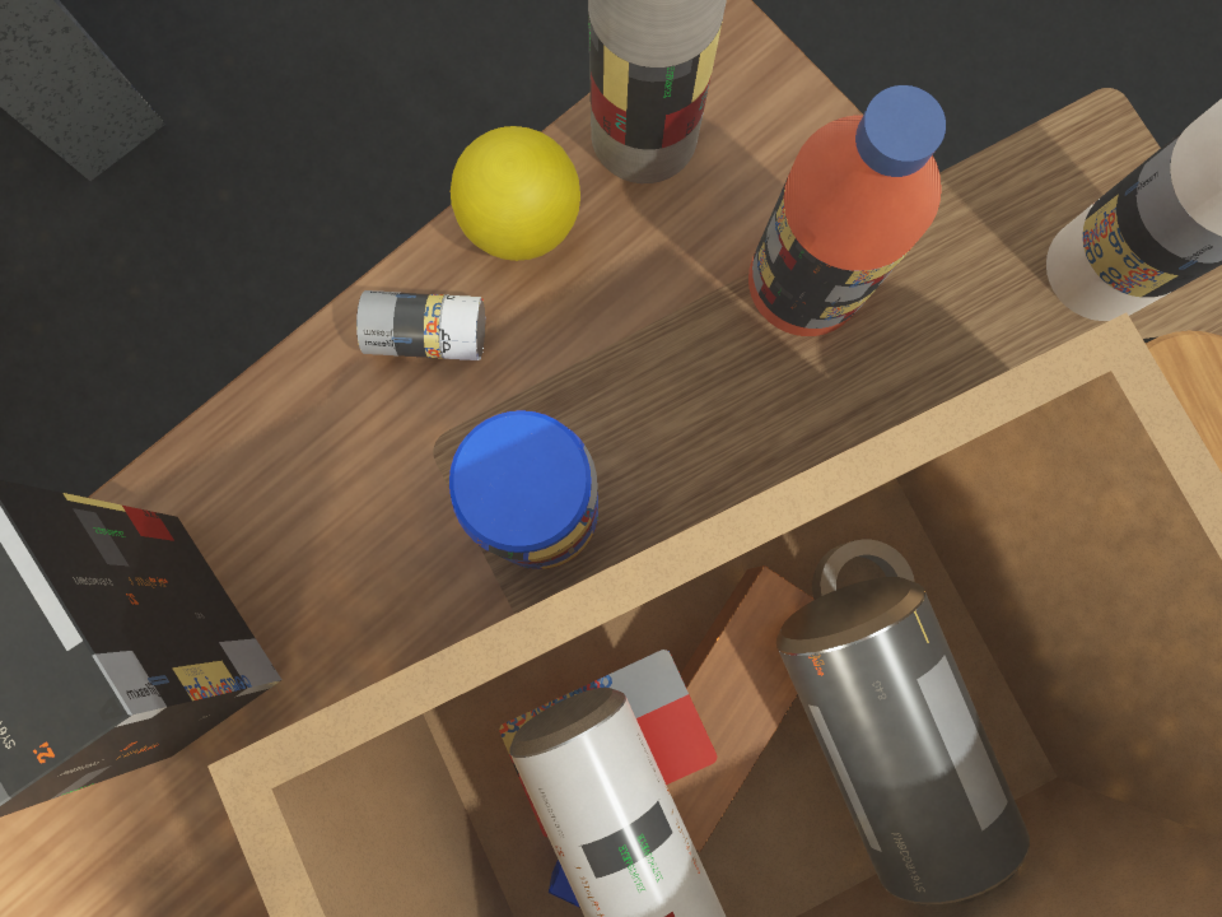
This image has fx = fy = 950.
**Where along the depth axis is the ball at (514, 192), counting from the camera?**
Roughly 456 millimeters.

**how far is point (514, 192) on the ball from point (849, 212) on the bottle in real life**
Roughly 164 millimeters.

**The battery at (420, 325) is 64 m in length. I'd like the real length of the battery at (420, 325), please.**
That 64 m doesn't fit this picture. I'd estimate 64 millimeters.

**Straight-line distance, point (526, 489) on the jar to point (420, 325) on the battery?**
Roughly 149 millimeters.

